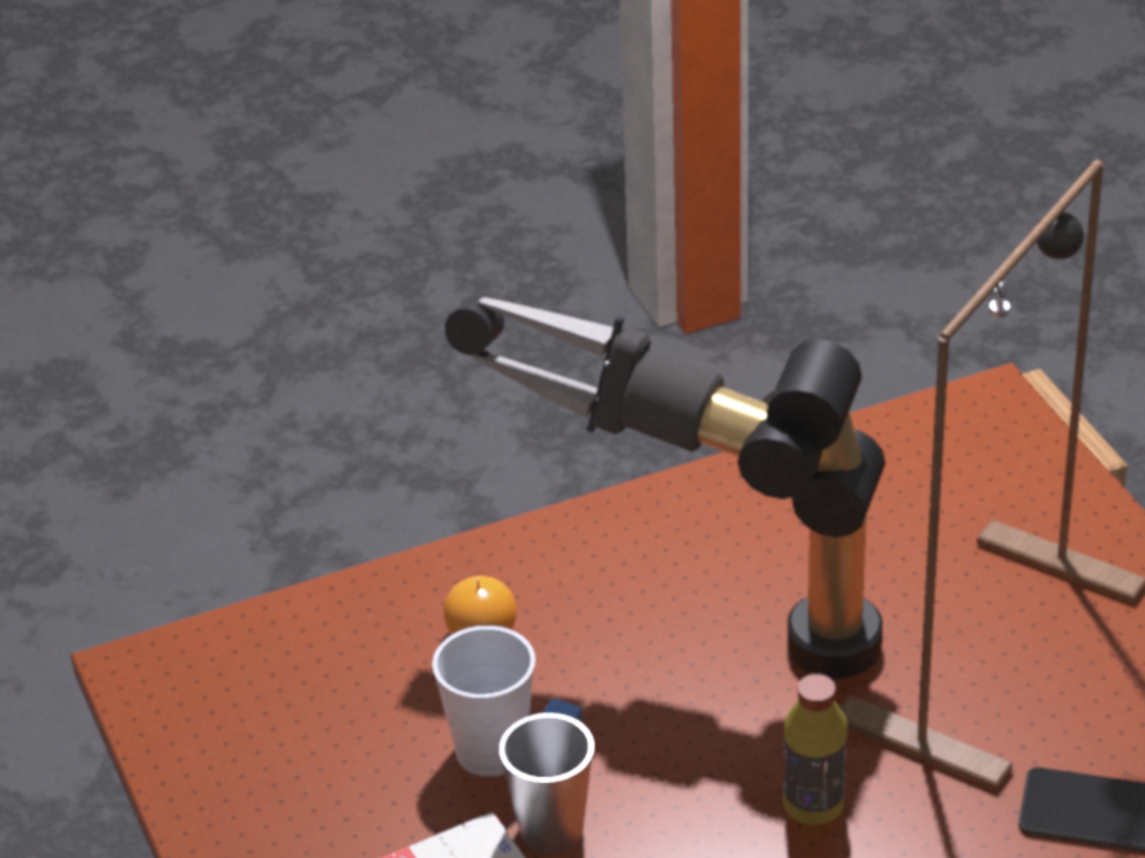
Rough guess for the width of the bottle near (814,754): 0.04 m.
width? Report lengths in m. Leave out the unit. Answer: 0.05
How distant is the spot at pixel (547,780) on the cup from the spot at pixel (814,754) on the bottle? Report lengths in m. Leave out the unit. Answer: 0.22
